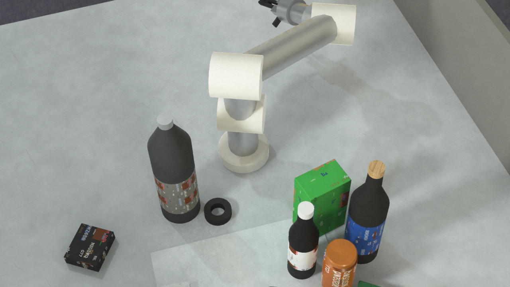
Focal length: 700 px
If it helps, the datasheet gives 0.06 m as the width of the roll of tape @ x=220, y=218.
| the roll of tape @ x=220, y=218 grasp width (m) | 0.06 |
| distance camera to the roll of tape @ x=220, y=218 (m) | 1.52 |
